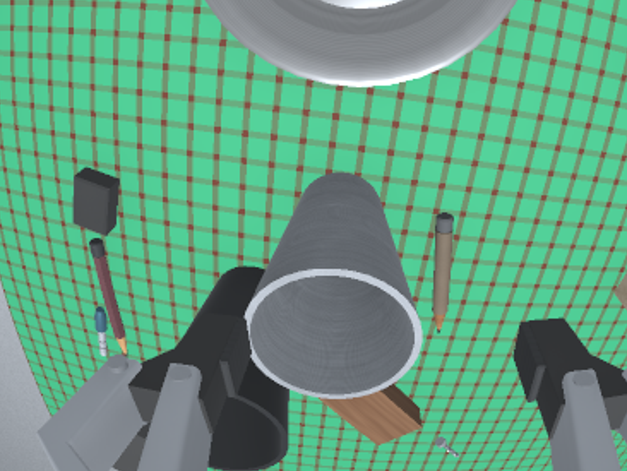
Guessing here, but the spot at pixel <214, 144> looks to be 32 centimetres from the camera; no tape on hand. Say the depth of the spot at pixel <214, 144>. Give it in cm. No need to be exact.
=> 27 centimetres or so.
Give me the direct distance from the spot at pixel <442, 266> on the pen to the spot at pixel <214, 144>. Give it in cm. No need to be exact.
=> Around 15 centimetres.
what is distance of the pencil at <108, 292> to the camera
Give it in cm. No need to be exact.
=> 32 centimetres from the camera.
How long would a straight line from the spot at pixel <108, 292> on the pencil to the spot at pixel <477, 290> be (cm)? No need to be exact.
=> About 26 centimetres apart.
